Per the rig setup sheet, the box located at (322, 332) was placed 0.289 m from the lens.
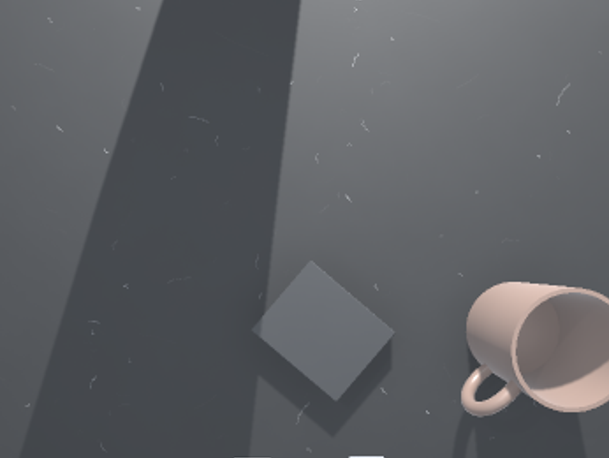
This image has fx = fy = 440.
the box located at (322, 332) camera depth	0.289 m
